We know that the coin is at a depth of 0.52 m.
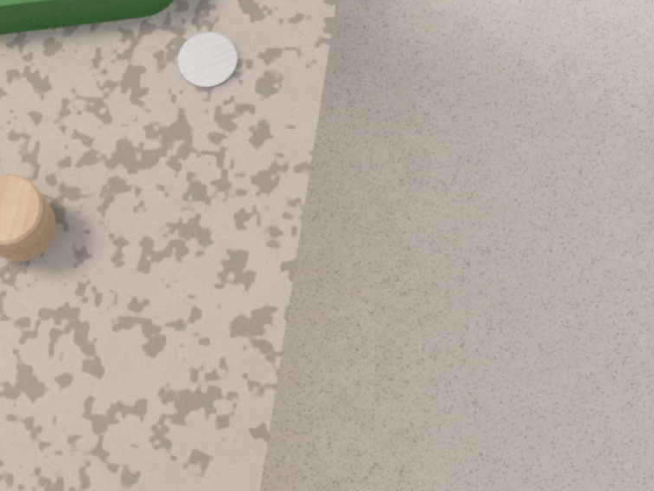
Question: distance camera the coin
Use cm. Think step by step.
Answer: Depth = 52.0 cm (given)
So the depth is 52.0 cm.
